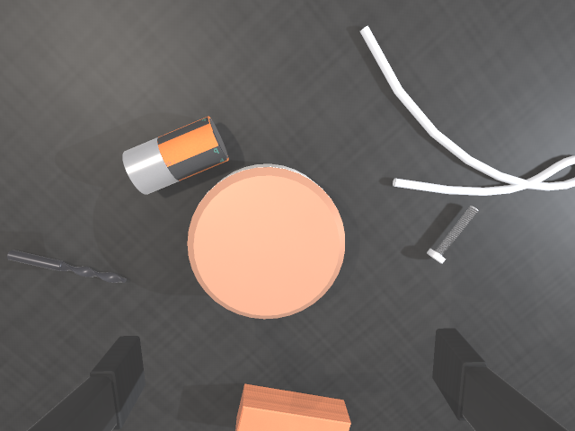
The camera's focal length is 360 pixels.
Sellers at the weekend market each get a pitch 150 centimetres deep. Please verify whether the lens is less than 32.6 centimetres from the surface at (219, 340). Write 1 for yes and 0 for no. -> 1
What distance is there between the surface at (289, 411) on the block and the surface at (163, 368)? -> 8.7 centimetres
